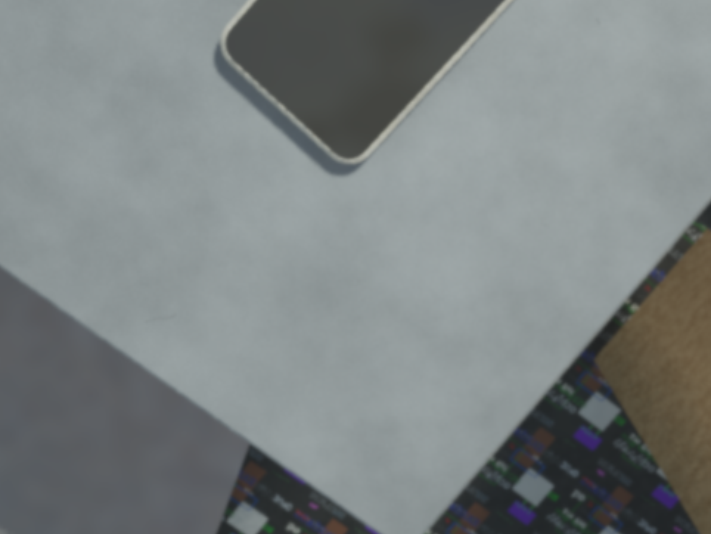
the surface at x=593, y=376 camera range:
1356 millimeters
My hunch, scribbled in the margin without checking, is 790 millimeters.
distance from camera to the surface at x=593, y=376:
1356 millimeters
